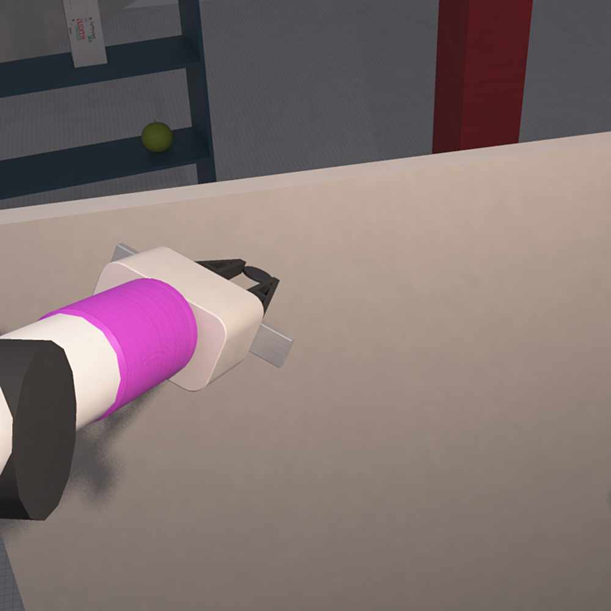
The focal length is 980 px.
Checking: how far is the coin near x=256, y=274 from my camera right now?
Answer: 57.4 centimetres
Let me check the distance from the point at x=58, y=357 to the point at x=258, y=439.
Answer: 49.9 centimetres
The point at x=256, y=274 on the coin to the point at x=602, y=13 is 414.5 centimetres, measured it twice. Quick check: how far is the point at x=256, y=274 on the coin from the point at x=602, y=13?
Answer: 414.5 centimetres
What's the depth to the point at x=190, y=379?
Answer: 45.6 centimetres
